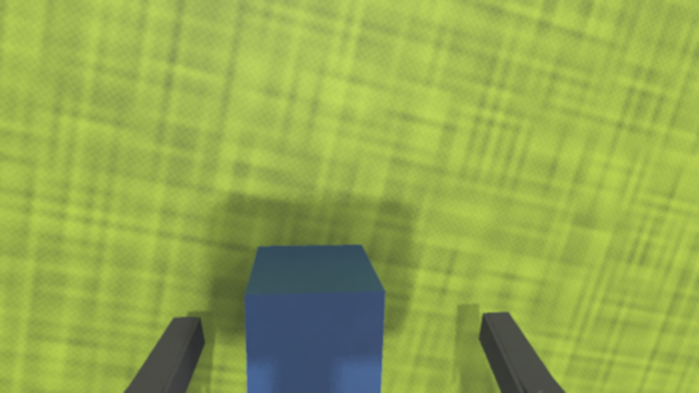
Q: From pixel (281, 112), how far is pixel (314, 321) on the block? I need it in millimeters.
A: 62
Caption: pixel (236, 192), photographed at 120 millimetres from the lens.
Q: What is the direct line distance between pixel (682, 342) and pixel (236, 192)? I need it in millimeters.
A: 161
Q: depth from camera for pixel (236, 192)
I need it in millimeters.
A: 120
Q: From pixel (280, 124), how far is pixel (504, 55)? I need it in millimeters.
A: 67
